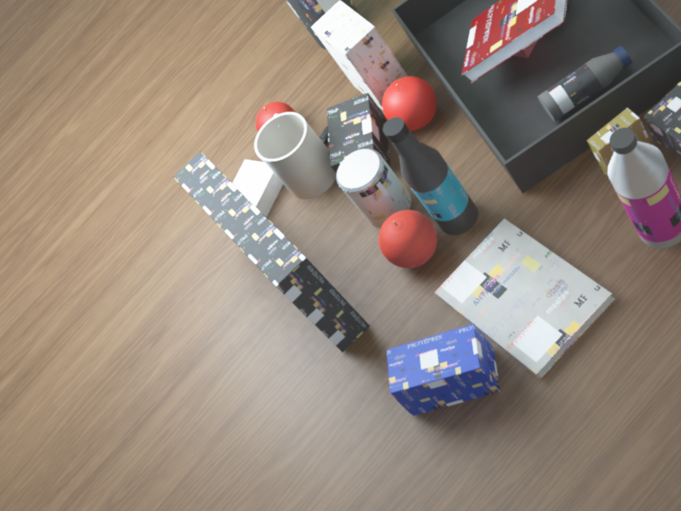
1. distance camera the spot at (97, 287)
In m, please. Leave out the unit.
2.08
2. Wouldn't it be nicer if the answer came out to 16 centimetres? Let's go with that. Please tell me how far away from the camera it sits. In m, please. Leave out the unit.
2.08
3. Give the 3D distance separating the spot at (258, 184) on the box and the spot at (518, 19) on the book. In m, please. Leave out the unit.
0.48
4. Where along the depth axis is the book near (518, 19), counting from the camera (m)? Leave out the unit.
1.81
